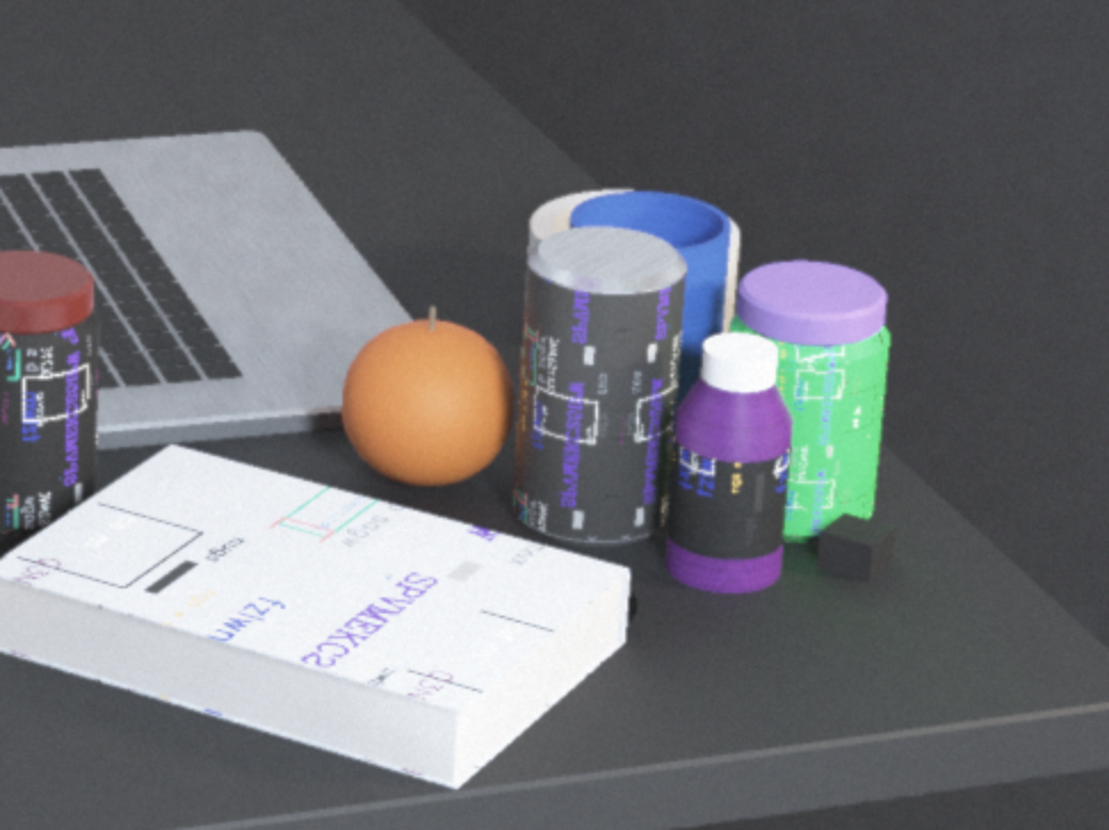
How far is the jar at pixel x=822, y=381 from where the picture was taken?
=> Approx. 1.87 meters
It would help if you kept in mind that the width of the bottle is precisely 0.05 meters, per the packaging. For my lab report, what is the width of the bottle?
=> 0.05 meters
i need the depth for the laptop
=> Approx. 2.34 meters
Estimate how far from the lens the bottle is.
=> Approx. 1.98 meters
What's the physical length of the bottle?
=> Approx. 0.12 meters
